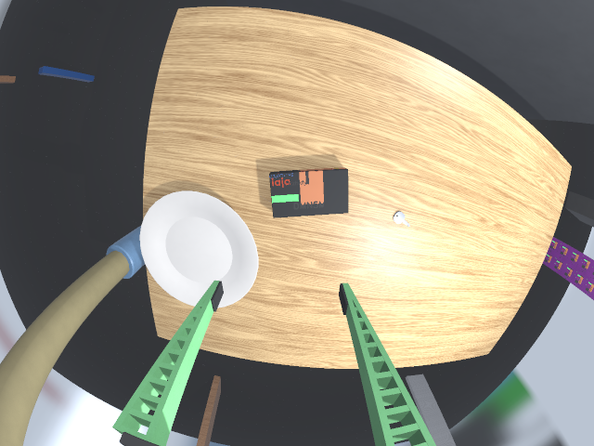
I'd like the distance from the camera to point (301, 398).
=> 195.3 cm
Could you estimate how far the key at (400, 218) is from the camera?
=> 43.5 cm
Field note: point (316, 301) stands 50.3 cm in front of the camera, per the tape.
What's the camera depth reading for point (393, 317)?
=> 53 cm
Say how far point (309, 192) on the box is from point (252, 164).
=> 11.3 cm
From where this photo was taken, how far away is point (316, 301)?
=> 50.3 cm
